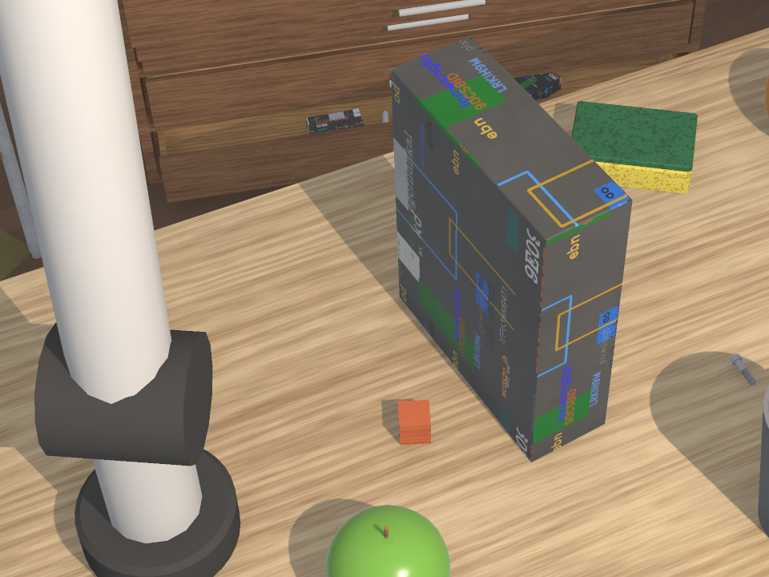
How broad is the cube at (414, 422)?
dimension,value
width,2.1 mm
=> Roughly 2.1 centimeters. The 2.1 mm figure must have the wrong number or unit.
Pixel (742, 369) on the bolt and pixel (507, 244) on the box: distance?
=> 24.7 centimeters
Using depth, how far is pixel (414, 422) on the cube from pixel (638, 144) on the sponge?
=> 30.4 centimeters
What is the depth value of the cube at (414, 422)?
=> 106.7 centimeters
